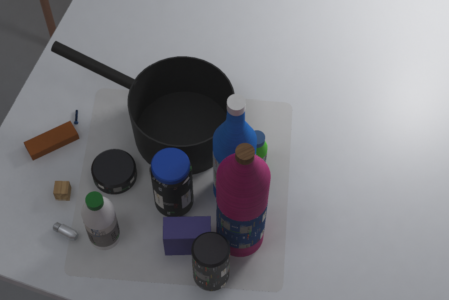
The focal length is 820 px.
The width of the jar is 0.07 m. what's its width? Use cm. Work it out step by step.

Actual size ≈ 7.0 cm (from the question)
Answer: 7.0 cm
